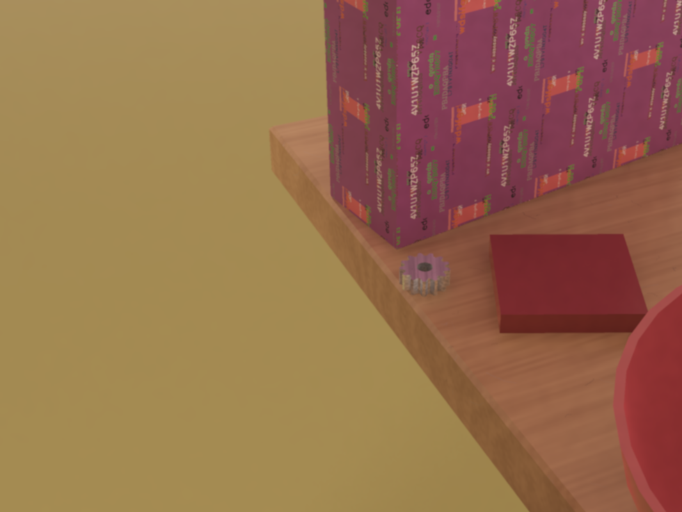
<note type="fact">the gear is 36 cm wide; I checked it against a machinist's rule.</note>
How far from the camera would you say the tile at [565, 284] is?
48.3 cm.
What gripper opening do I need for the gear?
I think there's been a mix-up: it looks like 2.1 cm, not 36 cm.
